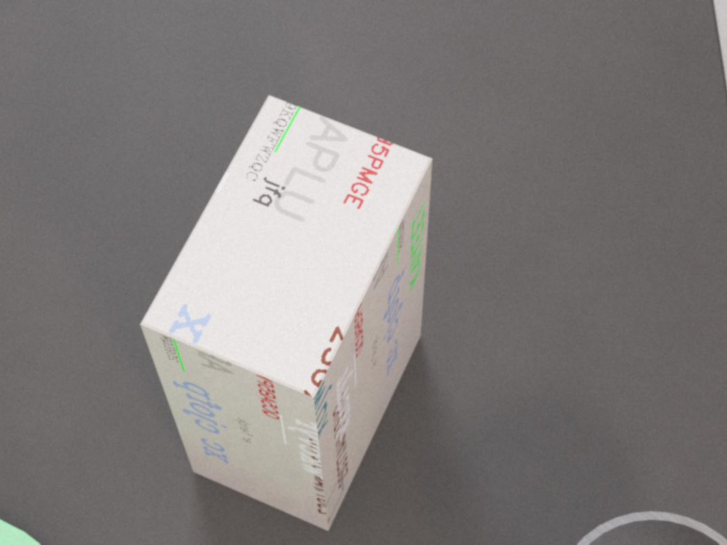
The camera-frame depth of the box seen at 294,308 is 49.5 centimetres.
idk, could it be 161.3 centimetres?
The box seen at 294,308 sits 49.5 centimetres from the camera.
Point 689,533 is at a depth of 53.4 centimetres.
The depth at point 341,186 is 51.5 centimetres.
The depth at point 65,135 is 70.8 centimetres.
